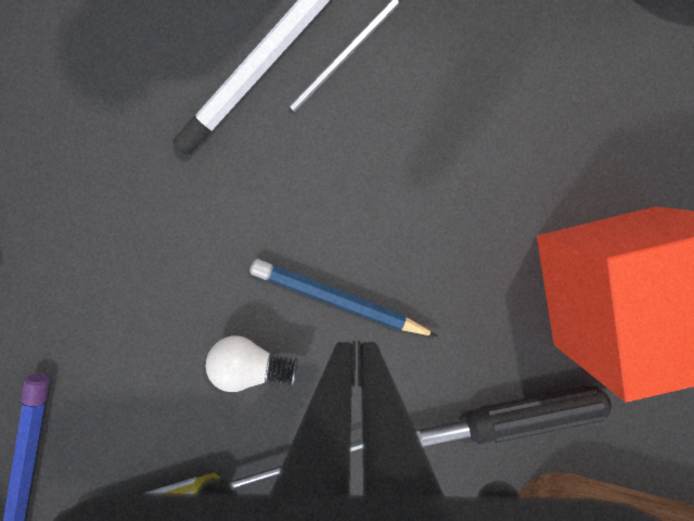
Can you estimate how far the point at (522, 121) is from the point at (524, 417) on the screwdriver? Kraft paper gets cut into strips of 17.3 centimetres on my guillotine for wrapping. 12.5 centimetres
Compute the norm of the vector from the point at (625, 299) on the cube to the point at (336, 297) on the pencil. 10.3 centimetres
